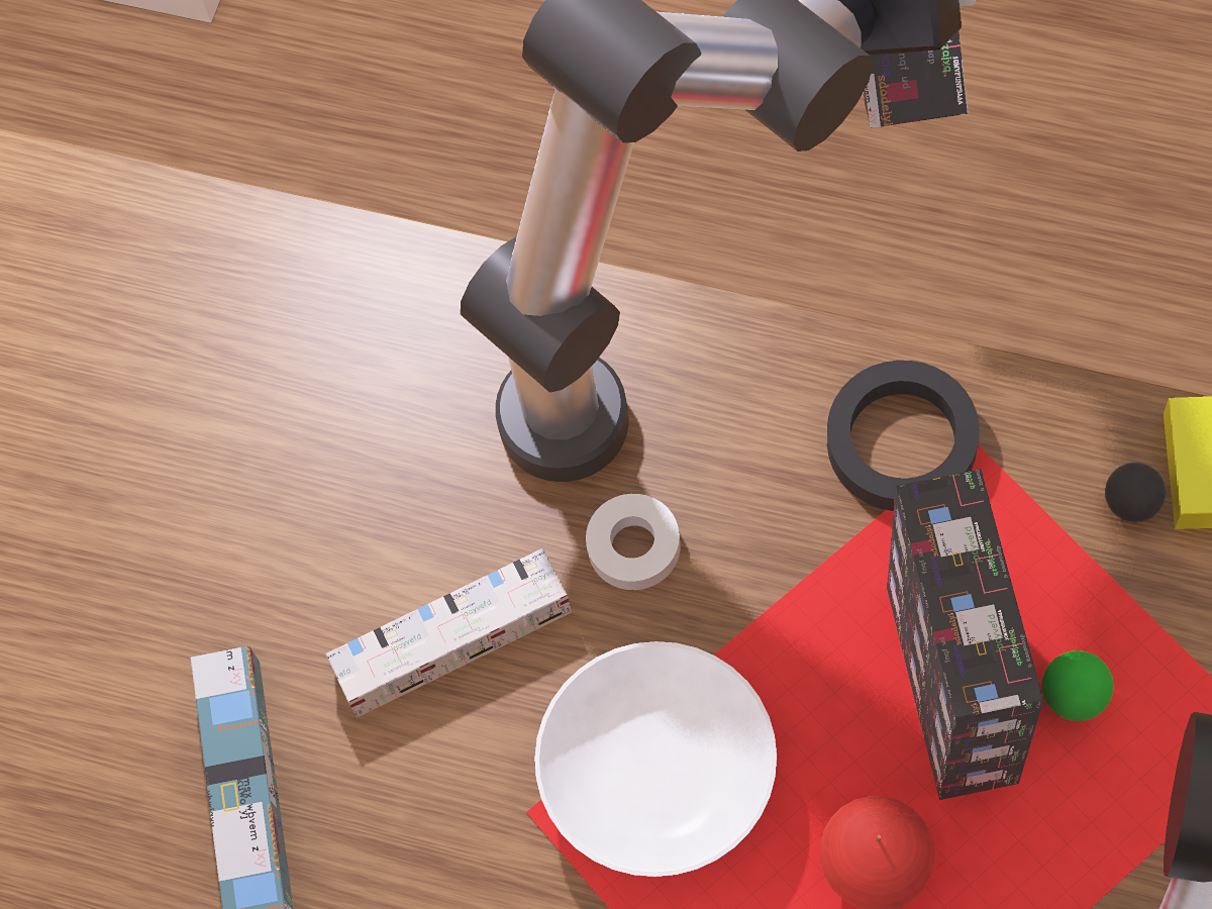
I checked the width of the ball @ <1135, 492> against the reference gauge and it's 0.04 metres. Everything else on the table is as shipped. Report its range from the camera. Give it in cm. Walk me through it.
Real size = 4.0 cm (given)
Edge pixels: (1105, 492), (1166, 492)
Apparent size = 1166 - 1105 = 61 px
Focal length ~ 2560 px
Depth = focal length * real size / apparent size = 2560 * 4.0 / 61 = 167.9 cm
